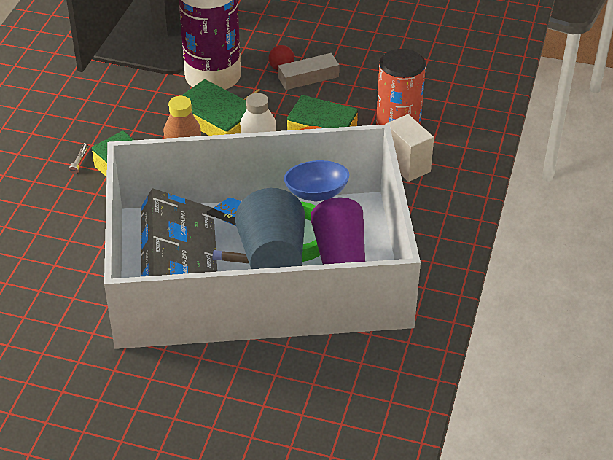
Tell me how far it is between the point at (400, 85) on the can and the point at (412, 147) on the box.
approximately 0.1 meters
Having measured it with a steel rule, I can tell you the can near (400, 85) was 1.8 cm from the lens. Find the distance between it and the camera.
That 1.8 cm doesn't fit this picture. I'd estimate 1.79 meters.
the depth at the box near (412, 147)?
approximately 1.75 meters
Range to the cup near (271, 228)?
approximately 1.56 meters
